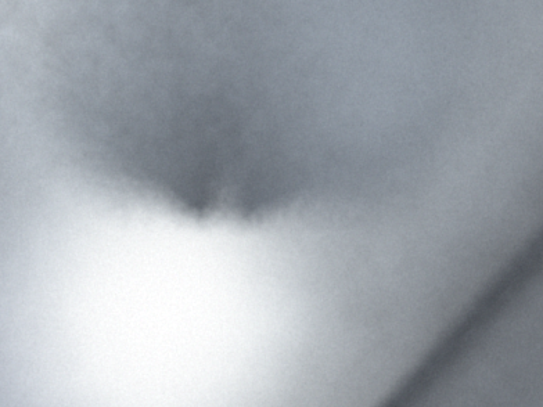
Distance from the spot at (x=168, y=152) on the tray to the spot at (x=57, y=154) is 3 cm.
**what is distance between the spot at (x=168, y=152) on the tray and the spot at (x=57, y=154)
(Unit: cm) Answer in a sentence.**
That's given as 3 cm.

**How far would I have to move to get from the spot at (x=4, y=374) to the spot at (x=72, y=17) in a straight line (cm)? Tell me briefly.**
11 cm

